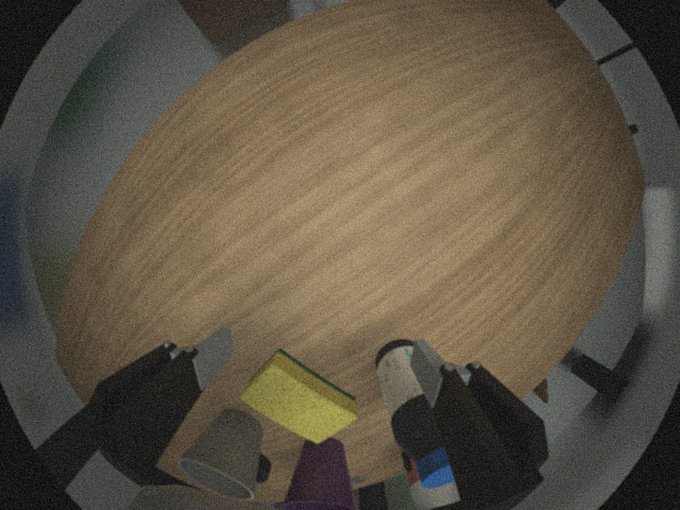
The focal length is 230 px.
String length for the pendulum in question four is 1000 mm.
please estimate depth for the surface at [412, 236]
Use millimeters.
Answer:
approximately 183 mm
